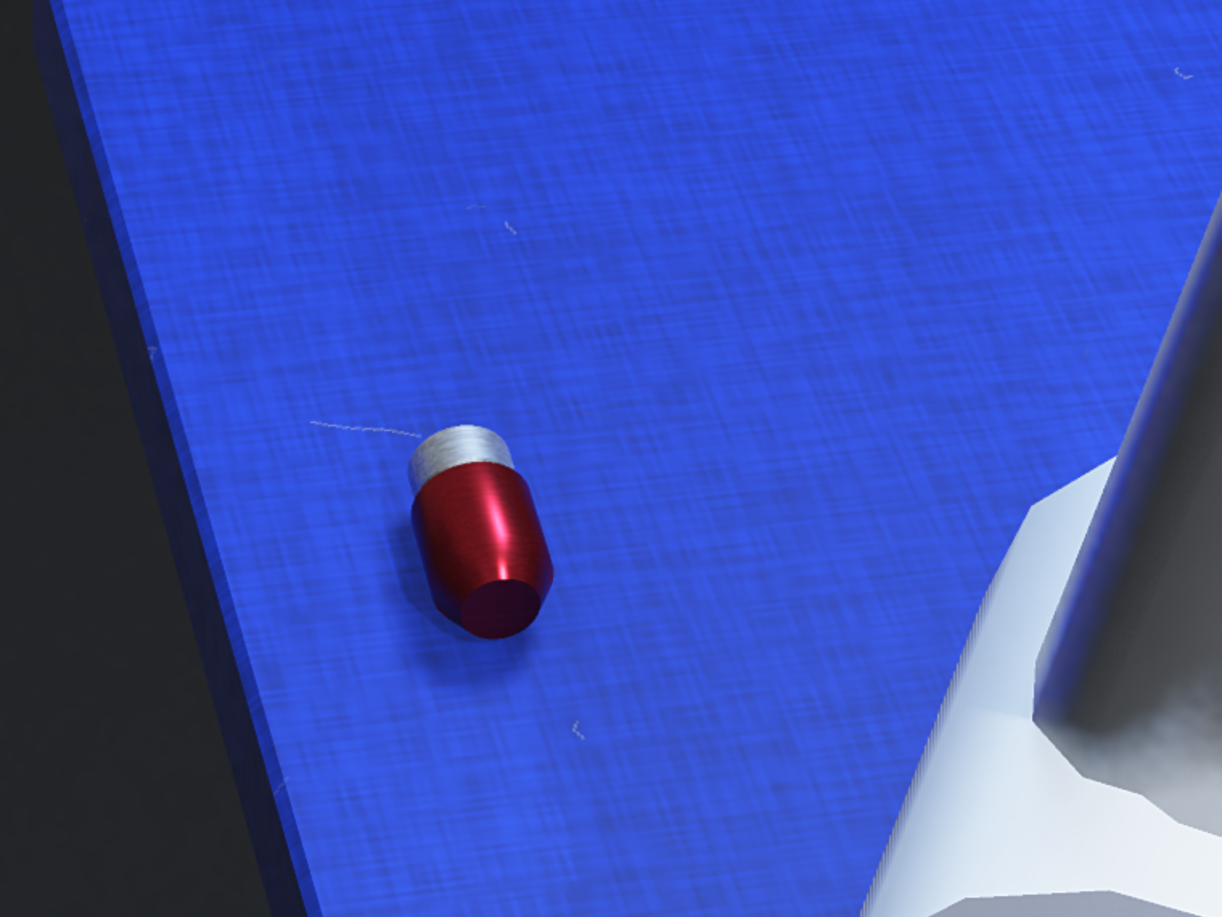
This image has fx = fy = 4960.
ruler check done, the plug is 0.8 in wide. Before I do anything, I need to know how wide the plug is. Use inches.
0.8 in.
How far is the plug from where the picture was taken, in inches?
32.6 in.
